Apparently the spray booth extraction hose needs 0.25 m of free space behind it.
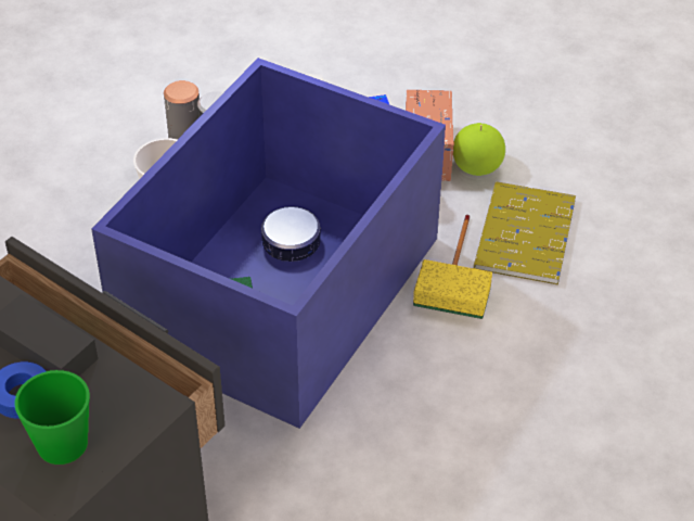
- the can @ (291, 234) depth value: 2.02 m
